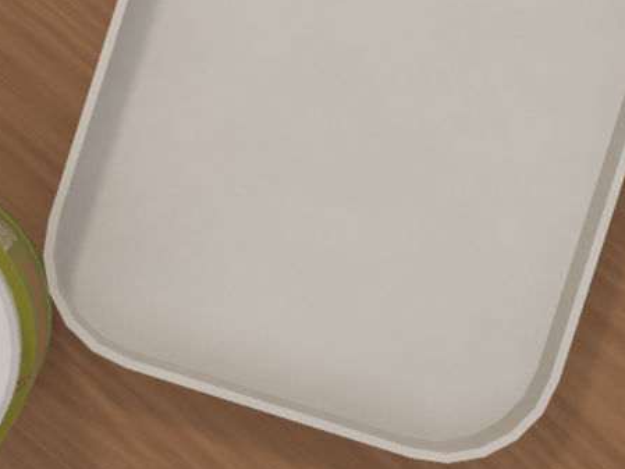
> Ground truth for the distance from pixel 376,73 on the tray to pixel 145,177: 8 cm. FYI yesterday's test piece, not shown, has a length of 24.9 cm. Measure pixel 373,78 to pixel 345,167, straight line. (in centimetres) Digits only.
2.9
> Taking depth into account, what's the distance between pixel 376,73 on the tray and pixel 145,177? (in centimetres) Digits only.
8
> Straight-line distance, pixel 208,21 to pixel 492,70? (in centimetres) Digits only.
9.1
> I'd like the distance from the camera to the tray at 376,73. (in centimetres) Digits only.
78.5
